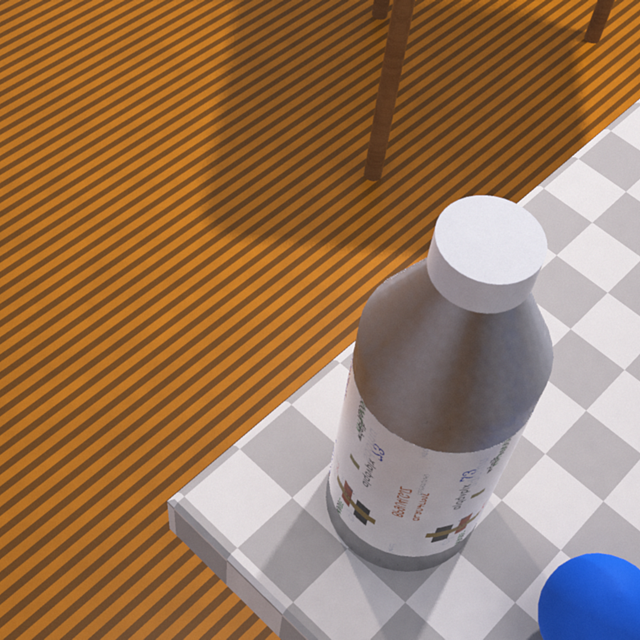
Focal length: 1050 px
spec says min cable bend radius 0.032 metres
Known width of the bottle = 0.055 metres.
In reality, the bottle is 0.055 metres wide.
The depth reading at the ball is 0.334 metres.
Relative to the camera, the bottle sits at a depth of 0.283 metres.
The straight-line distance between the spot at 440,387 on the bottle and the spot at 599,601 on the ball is 0.105 metres.
